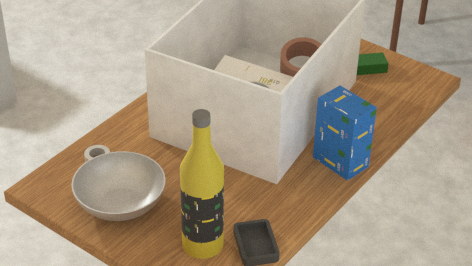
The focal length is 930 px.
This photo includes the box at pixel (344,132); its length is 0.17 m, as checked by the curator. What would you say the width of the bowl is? 0.18 m
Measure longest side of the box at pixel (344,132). 0.17 m end to end.
